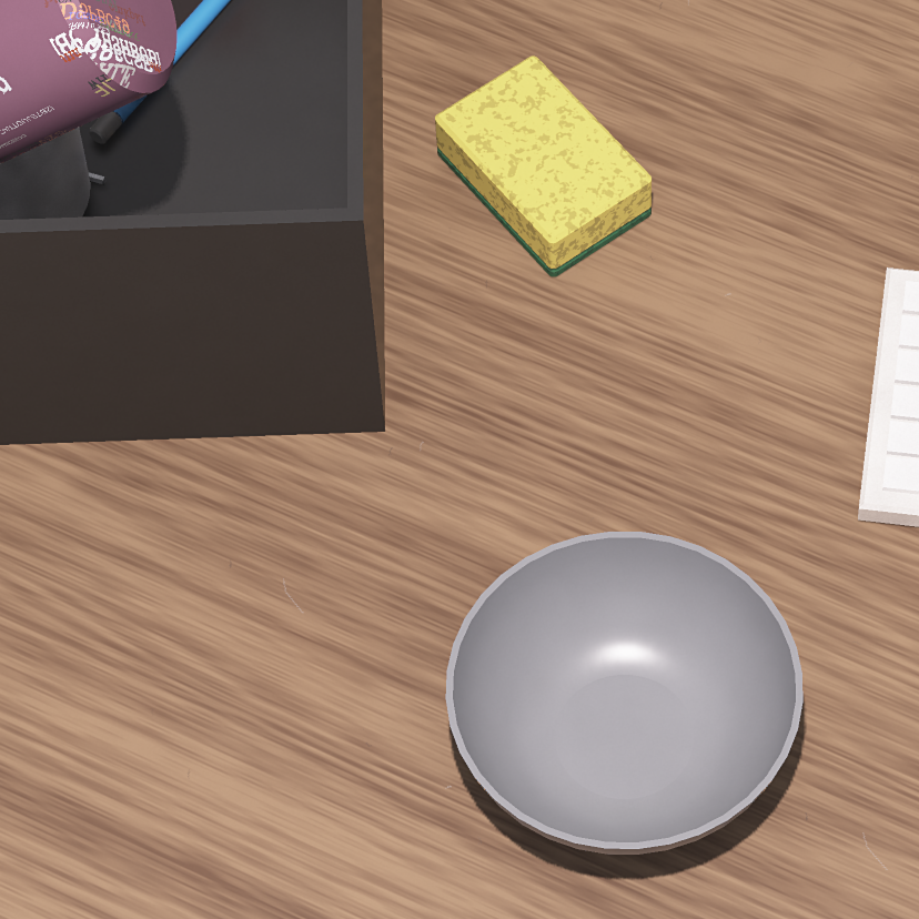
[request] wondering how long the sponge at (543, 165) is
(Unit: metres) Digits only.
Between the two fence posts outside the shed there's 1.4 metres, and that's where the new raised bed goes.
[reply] 0.1
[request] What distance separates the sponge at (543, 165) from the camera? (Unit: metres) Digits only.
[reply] 1.81
